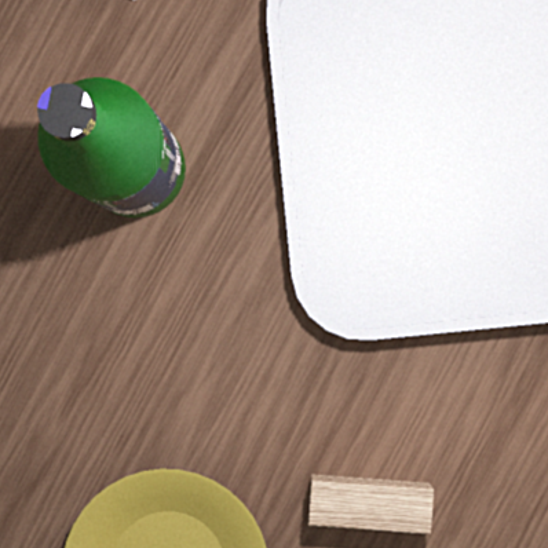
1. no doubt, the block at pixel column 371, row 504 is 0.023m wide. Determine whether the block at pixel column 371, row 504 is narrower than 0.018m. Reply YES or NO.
NO
